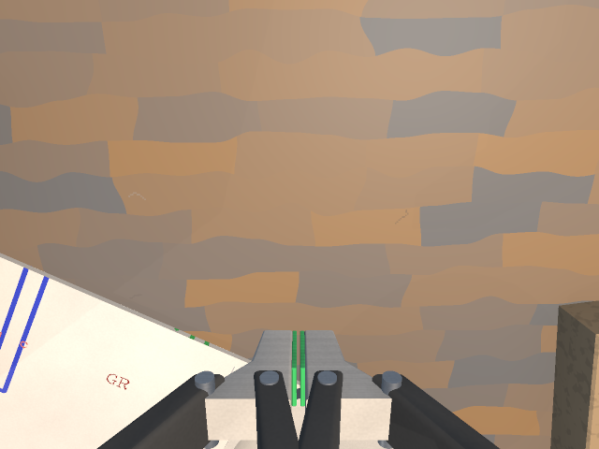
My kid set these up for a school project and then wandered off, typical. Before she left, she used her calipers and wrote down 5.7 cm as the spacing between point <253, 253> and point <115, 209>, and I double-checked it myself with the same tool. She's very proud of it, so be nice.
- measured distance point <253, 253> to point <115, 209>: 5.7 cm.
